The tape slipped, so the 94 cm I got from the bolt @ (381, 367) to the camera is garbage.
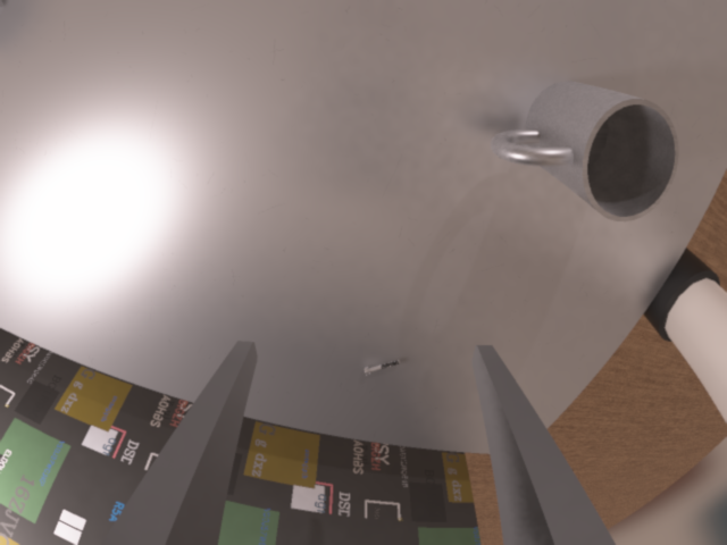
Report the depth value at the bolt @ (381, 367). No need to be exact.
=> 33 cm
